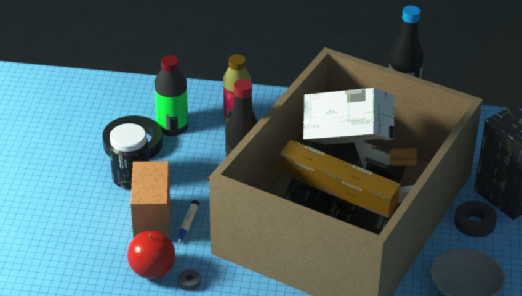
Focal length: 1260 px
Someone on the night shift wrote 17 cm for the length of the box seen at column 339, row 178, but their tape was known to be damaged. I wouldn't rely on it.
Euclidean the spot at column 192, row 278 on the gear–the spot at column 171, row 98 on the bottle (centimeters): 38
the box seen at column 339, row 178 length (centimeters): 21
